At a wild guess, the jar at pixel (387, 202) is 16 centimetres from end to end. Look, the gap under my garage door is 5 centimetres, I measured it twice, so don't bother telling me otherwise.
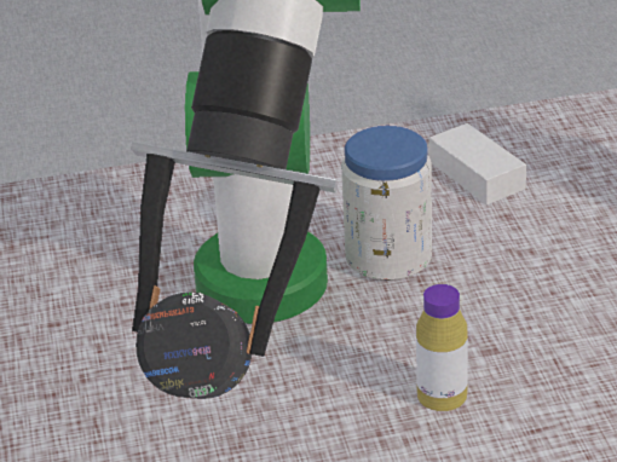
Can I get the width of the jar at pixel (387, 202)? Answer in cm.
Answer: 8 centimetres
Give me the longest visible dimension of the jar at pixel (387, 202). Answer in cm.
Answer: 14 centimetres
